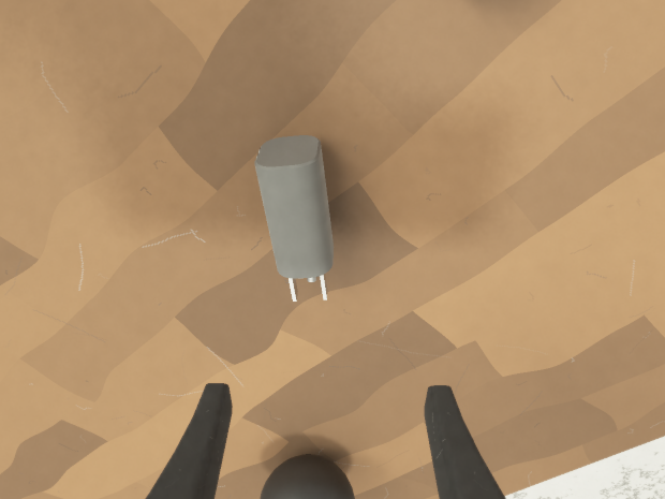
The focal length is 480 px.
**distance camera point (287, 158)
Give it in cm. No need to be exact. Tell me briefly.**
That's 16 cm.

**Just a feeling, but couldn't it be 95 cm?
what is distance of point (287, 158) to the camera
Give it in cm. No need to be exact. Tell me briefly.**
I'd say 16 cm.

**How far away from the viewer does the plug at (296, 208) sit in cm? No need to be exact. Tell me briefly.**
About 17 cm.

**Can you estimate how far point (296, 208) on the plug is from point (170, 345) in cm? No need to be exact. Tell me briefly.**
It comes to 13 cm.

